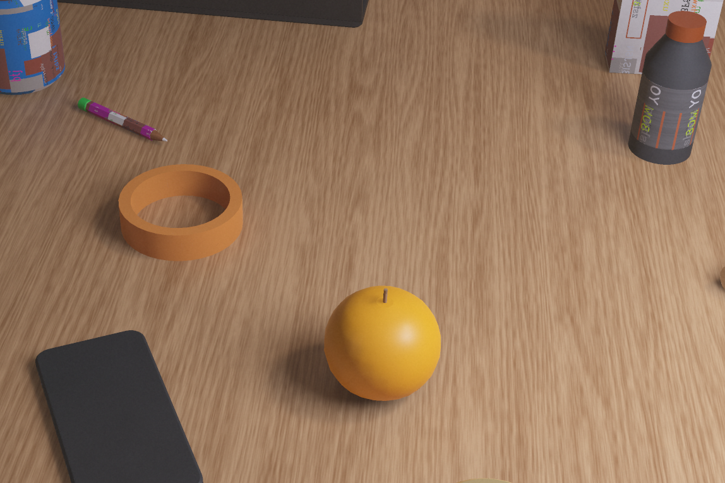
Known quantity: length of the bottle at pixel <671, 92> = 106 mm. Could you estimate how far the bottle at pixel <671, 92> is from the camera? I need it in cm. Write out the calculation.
Actual size = 10.6 cm, as given
Edges: (655, 163), (689, 11)
Size in the image = sqrt((689 - 655)^2 + (163 - 11)^2) = 156 px
Focal length ≈ 1240 px
Distance from the camera = focal length * actual size / size in the image = 1240 * 10.6 / 156 = 84.3 cm
